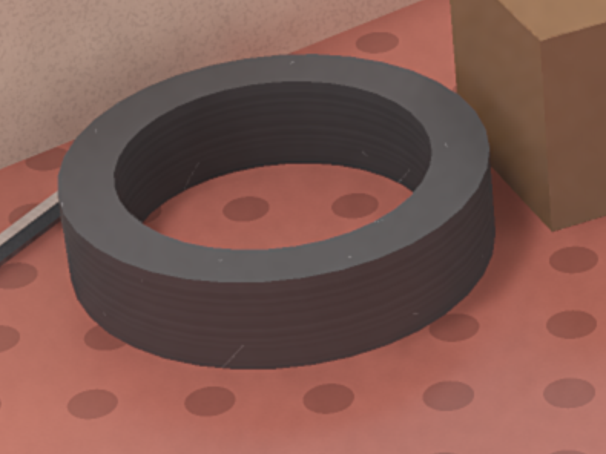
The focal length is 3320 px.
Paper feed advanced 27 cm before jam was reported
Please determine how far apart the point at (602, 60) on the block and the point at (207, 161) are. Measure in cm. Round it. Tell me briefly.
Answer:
Around 11 cm.
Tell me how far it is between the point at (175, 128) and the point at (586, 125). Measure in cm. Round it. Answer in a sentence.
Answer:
They're about 10 cm apart.
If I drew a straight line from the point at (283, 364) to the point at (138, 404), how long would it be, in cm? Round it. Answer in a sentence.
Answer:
I get 3 cm.
